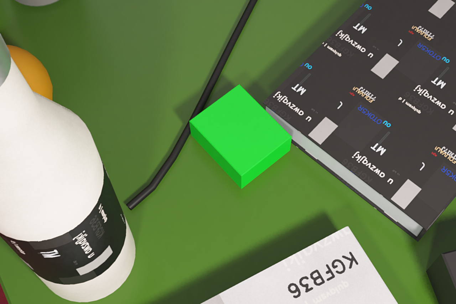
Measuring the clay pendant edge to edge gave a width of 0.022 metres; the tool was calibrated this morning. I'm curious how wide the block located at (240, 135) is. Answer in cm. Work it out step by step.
Depth ~ 45.5 cm
Opposite edges: (212, 104), (269, 166)
Apparent span = sqrt((269 - 212)**2 + (166 - 104)**2) = 84 px
Focal length ~ 710 px
Physical span = depth * apparent span / focal length = 45.5 * 84 / 710 = 5.4 cm
